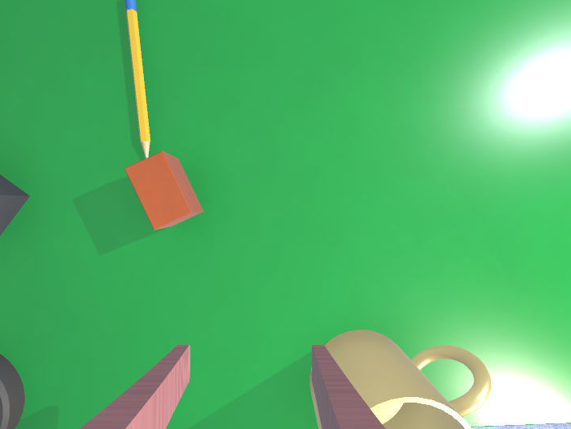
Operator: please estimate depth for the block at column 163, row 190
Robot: 252 mm.
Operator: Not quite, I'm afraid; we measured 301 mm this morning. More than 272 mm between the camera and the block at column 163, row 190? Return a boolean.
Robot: True
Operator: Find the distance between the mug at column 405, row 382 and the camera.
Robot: 255 mm.
